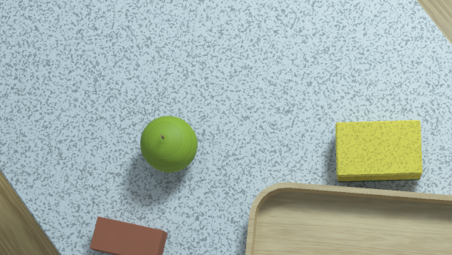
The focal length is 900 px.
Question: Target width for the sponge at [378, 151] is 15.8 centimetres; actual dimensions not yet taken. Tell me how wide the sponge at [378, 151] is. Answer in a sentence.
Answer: The sponge at [378, 151] measures 6.9 centimetres across.

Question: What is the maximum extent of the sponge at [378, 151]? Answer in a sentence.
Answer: The true length of the sponge at [378, 151], not its pixel size, is 9.8 centimetres.

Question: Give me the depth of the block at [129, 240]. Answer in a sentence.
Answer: The range from the camera to the block at [129, 240] is 103.2 centimetres.

